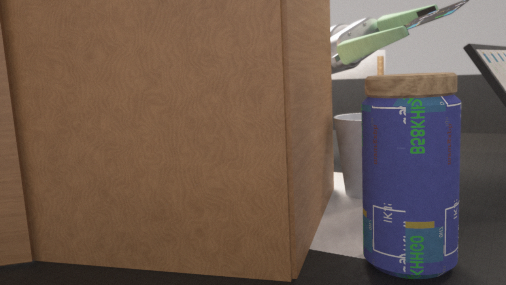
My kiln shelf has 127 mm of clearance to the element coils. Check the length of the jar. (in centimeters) 14.3 cm
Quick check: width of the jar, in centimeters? 6.7 cm
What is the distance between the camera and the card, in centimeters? 56.1 cm
